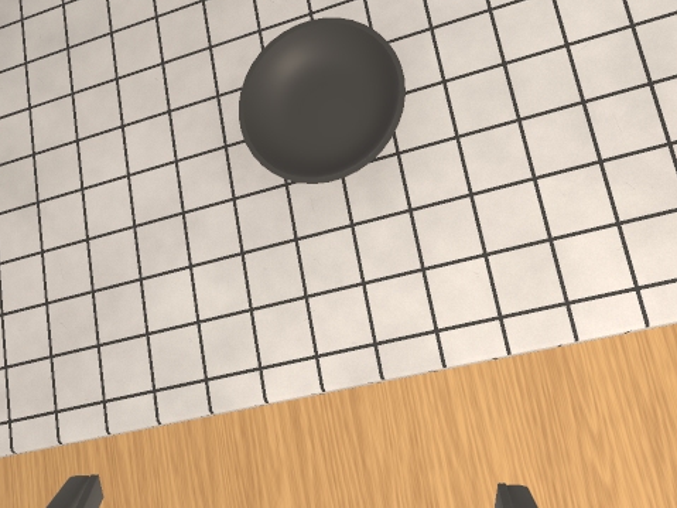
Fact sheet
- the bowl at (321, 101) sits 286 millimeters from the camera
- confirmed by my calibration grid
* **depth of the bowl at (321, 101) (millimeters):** 286
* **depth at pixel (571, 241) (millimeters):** 252
